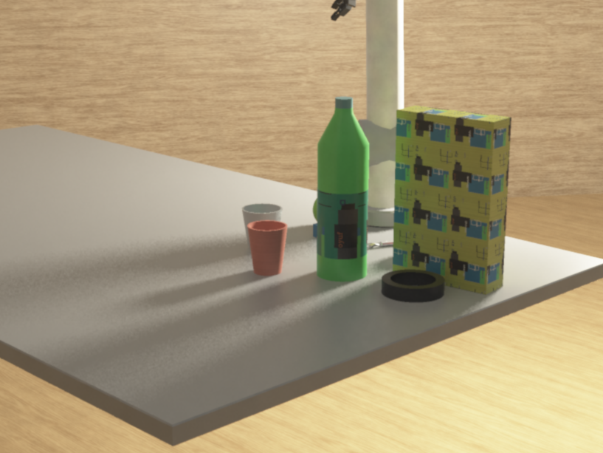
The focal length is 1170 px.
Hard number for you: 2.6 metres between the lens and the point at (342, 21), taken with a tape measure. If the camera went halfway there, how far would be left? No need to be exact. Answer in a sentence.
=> That comes to 1.3 metres.
